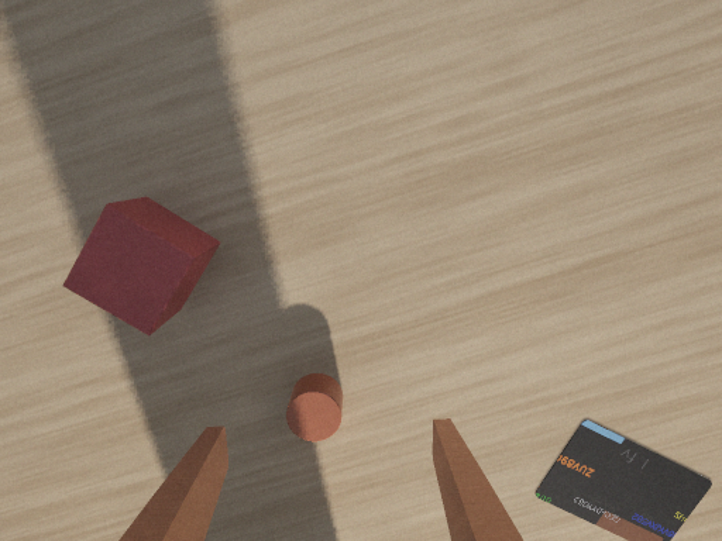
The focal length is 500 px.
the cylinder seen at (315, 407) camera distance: 25 cm
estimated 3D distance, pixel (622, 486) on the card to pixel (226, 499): 22 cm
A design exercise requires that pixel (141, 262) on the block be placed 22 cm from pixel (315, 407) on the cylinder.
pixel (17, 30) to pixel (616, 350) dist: 33 cm
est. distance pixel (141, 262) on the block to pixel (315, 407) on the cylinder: 11 cm
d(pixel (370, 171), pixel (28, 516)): 28 cm
